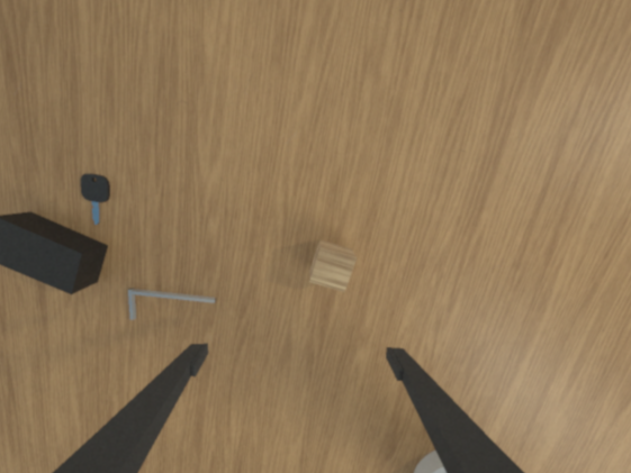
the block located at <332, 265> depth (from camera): 210 mm
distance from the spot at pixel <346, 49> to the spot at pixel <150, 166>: 179 mm
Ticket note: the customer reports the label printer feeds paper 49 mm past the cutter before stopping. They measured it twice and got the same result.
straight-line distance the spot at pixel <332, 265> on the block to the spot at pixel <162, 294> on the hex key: 158 mm
